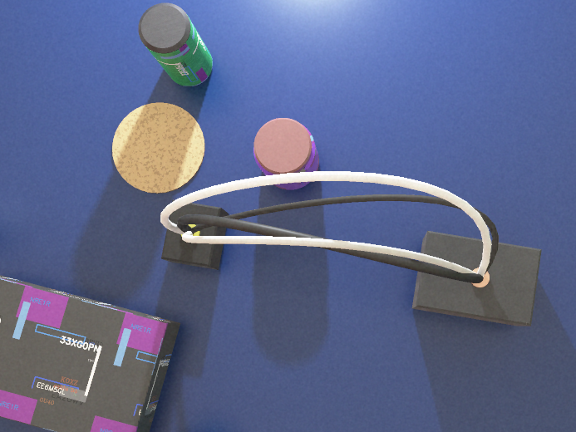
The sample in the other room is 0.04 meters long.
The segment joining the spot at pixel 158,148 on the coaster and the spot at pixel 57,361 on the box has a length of 0.26 meters.
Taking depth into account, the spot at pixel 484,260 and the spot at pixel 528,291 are 0.08 meters apart.
